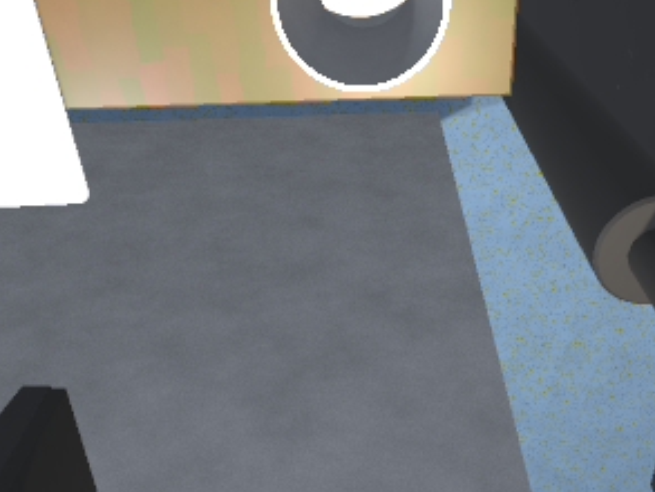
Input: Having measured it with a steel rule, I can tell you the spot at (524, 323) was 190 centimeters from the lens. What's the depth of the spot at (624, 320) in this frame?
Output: 187.6 centimeters
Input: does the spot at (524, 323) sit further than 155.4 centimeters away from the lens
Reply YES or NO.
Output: YES
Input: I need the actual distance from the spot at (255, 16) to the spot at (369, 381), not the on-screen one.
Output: 41.3 centimeters
